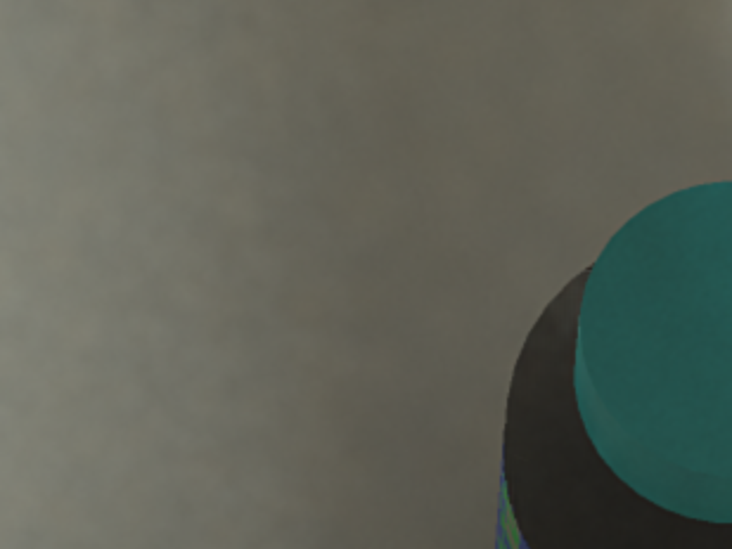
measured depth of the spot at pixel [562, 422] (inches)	20
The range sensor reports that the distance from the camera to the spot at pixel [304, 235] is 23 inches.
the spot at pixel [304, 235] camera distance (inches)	23
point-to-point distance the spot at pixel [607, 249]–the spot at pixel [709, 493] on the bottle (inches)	1
